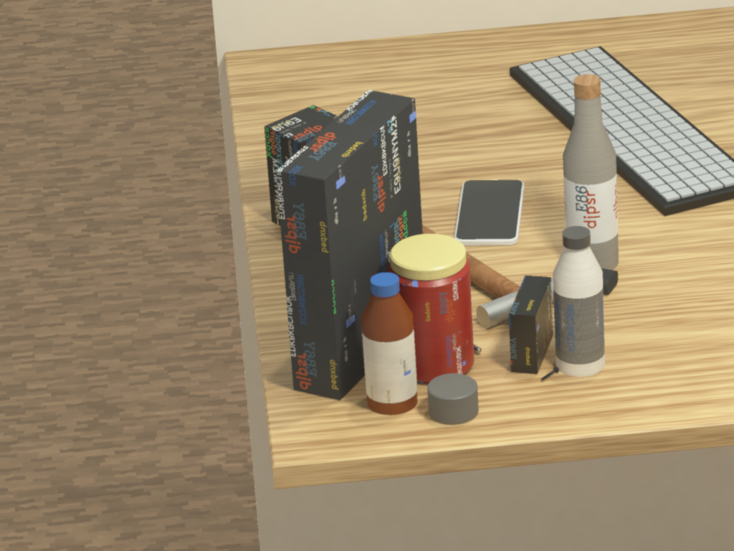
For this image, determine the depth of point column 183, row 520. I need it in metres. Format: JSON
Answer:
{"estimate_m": 5.12}
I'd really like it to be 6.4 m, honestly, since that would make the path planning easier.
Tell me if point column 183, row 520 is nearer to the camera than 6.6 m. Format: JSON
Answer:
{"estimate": true}
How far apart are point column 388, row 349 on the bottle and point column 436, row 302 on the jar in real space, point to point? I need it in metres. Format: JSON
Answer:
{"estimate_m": 0.08}
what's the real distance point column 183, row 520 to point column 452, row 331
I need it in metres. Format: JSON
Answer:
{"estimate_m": 1.53}
